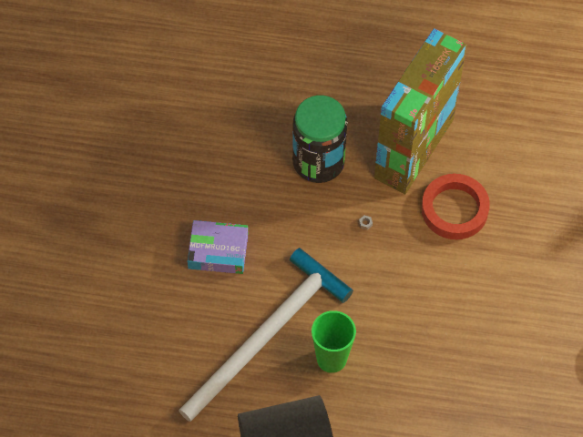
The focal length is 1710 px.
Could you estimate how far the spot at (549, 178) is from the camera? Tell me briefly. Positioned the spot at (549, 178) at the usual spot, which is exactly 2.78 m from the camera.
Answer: That's 2.78 m.
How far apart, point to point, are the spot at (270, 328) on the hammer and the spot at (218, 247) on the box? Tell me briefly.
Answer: I get 0.16 m.
